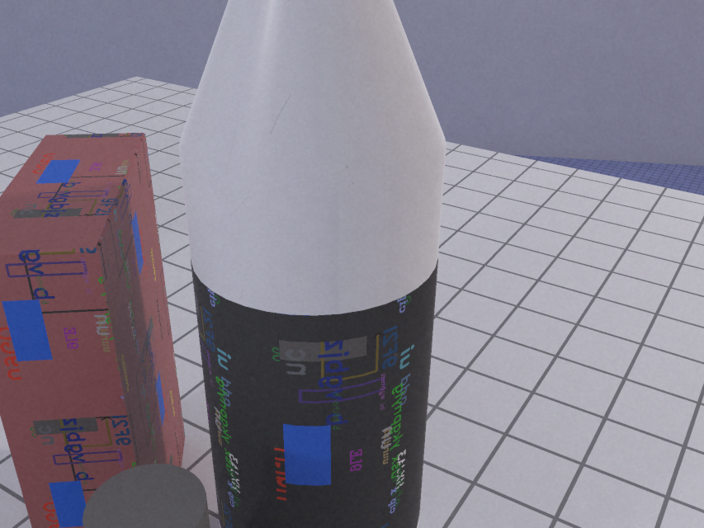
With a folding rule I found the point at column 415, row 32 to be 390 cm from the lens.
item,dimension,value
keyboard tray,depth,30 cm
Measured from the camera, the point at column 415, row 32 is 390 cm away.
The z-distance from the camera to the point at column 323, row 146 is 23.5 cm.
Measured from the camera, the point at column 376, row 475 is 30.4 cm away.
